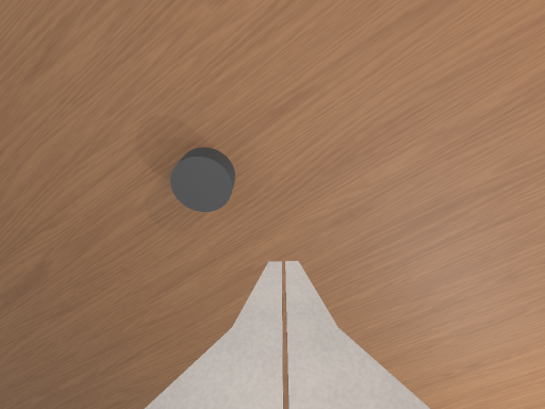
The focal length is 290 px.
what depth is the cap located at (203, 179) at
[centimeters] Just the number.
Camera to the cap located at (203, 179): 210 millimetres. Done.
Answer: 21
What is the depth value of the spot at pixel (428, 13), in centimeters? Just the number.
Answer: 17.6
